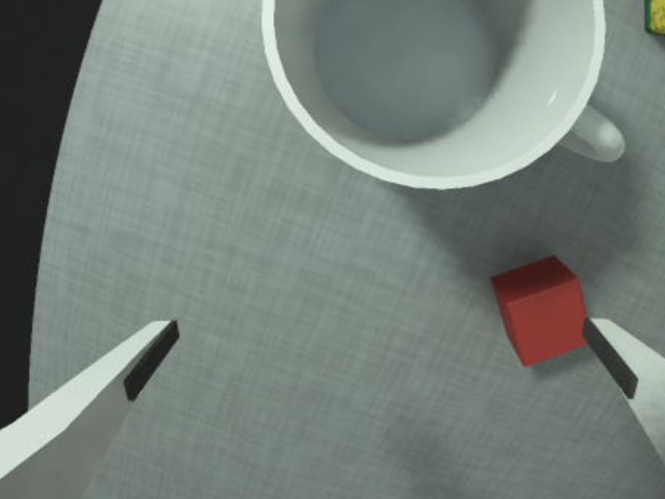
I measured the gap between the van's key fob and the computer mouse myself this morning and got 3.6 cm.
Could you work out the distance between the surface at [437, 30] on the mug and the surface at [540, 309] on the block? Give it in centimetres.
13.5 cm
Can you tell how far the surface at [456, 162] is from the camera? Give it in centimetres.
15.4 cm
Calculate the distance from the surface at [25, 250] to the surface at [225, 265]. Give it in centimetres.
119.8 cm
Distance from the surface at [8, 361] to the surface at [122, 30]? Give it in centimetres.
143.6 cm
